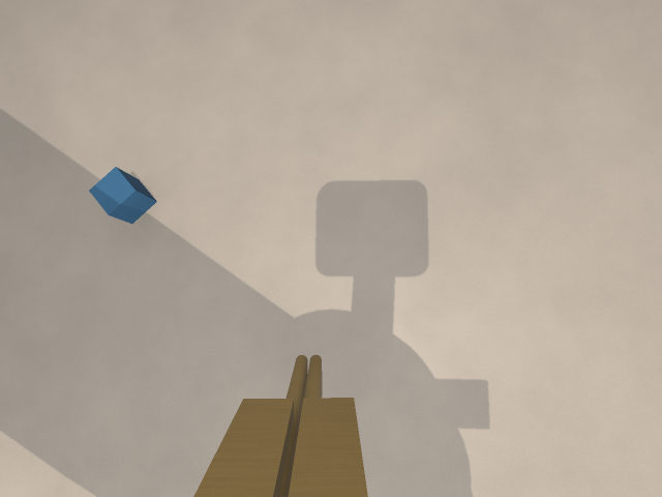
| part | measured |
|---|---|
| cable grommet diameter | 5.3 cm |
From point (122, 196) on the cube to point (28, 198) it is 7.9 cm.
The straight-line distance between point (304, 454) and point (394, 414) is 10 cm.
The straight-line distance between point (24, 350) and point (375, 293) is 19.7 cm.
